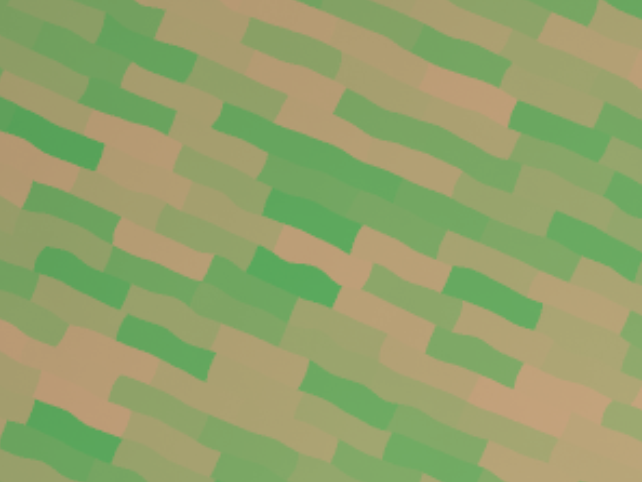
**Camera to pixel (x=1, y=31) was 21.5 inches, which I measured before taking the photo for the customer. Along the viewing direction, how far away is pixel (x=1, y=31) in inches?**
The camera is 21.5 inches from pixel (x=1, y=31).

